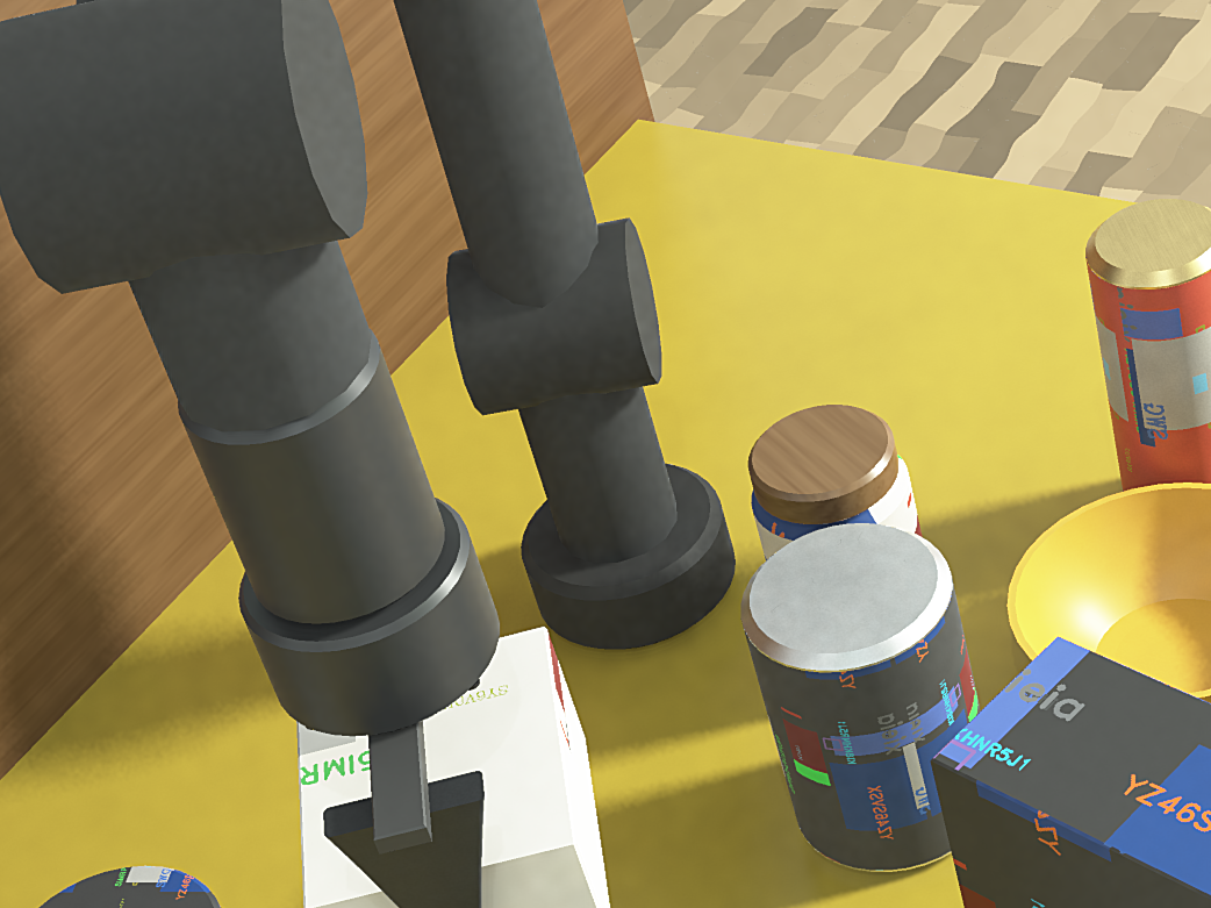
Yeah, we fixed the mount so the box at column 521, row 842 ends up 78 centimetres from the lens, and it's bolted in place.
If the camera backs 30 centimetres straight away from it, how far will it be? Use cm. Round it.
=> 108 centimetres.
